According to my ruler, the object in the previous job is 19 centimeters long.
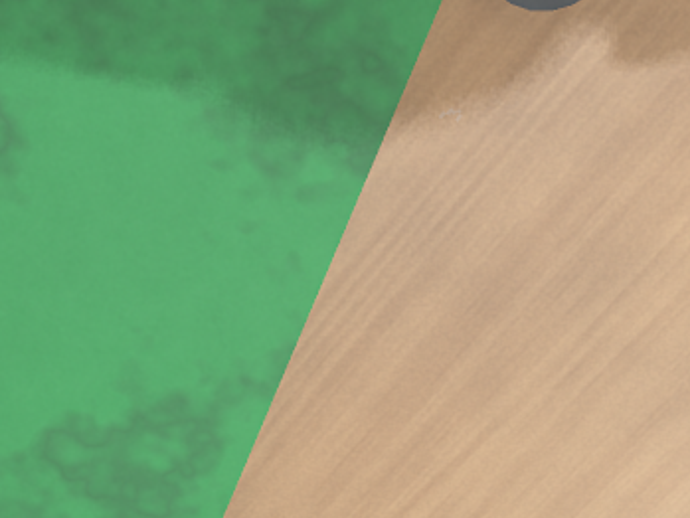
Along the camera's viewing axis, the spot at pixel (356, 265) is 23 centimeters out.
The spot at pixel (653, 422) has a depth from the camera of 25 centimeters.
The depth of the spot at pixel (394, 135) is 22 centimeters.
